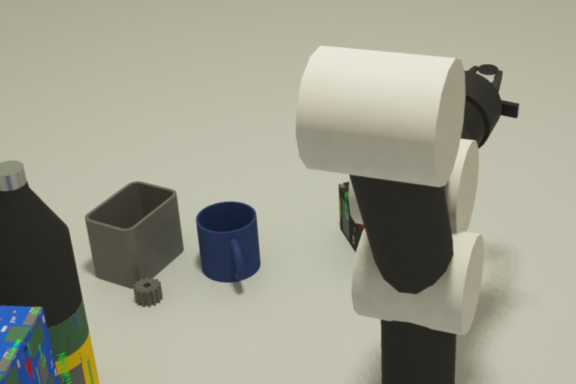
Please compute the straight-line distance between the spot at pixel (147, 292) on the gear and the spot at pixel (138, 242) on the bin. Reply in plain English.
I'd say 6.6 centimeters.
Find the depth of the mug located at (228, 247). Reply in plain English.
124.7 centimeters from the camera.
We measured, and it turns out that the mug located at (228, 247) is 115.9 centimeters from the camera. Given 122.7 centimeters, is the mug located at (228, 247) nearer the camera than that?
Yes
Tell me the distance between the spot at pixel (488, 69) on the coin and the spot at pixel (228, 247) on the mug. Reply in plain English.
36.2 centimeters
